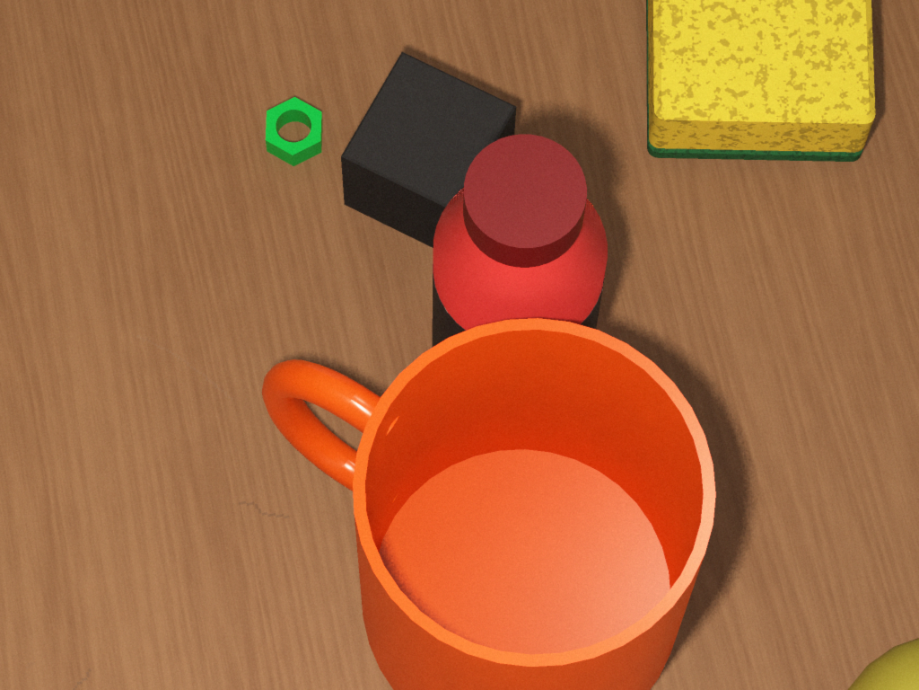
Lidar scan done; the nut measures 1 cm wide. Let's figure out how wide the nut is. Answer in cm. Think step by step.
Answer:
Actual span = 1.0 cm (given)
So the width is 1.0 cm.
